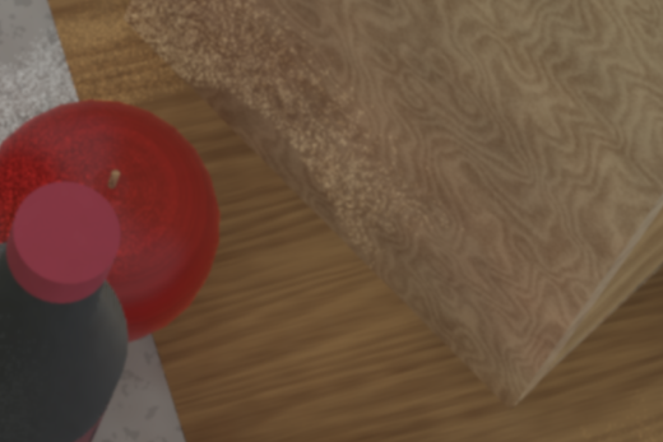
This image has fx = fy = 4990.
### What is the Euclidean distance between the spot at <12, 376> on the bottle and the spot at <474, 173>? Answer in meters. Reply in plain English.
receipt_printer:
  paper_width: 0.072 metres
That's roughly 0.17 metres.

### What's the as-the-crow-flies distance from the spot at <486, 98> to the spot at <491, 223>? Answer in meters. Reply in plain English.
Somewhere around 0.07 metres.

